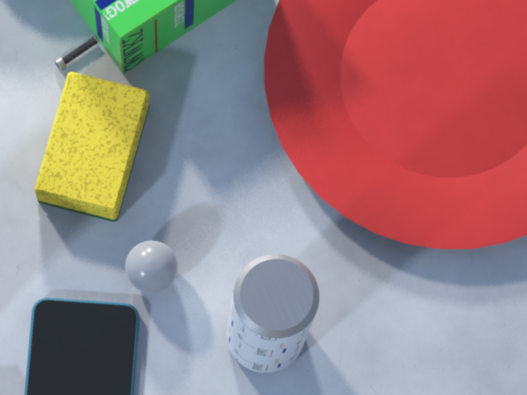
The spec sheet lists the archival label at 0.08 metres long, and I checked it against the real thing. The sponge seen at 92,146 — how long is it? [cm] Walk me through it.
Distance from the camera ≈ 119.8 cm
Edge pixels: (74, 211), (110, 81)
Size in pixels = √((110 − 74)² + (211 − 81)²) = 135 px
Focal length ≈ 1730 px
Real size = distance from the camera × size in pixels / focal length = 119.8 × 135 / 1730 = 9.3 cm
